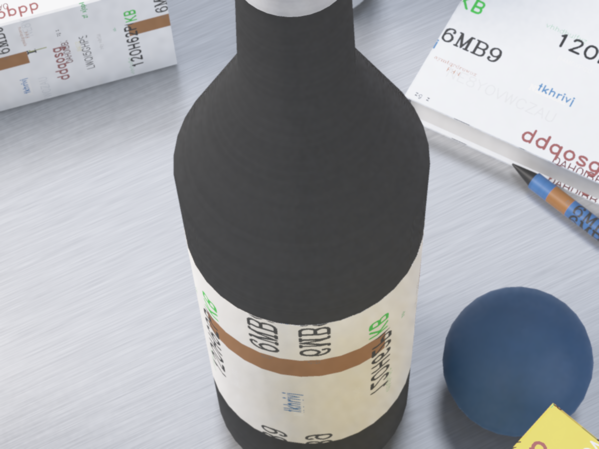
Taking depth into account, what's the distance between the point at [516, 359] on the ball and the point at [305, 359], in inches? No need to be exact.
4
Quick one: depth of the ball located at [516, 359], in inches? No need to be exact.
24
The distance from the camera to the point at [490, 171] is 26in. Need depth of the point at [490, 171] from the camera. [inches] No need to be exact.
26
